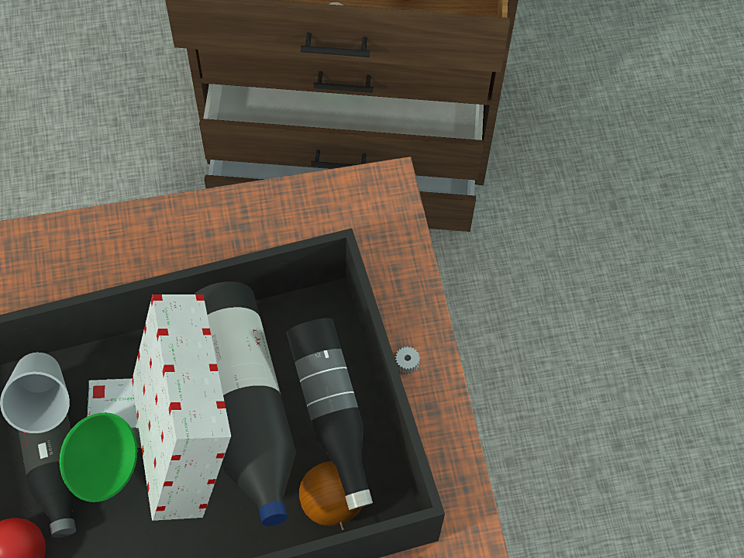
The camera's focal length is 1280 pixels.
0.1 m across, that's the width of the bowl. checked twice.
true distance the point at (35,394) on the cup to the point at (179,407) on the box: 0.3 m.
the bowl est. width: 0.1 m.
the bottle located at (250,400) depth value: 1.5 m.
